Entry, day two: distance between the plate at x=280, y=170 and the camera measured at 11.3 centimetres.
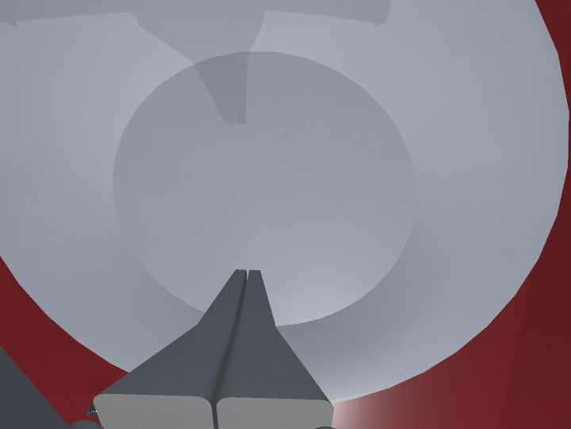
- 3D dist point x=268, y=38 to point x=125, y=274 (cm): 10
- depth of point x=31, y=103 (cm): 9.8
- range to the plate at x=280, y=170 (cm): 11.3
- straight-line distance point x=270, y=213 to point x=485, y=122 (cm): 7.2
